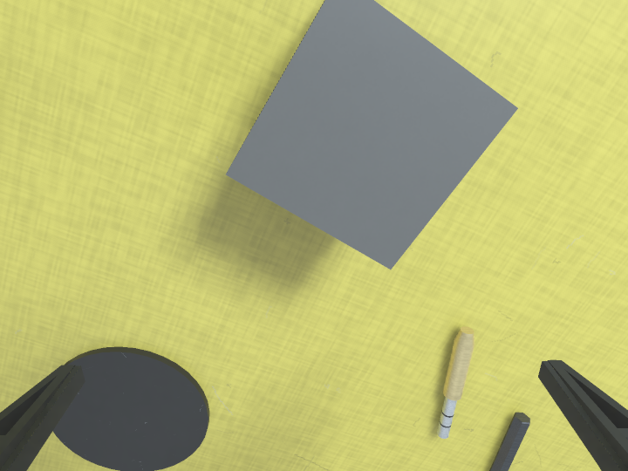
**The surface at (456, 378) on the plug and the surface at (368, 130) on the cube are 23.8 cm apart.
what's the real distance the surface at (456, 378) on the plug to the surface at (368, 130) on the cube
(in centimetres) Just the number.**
23.8

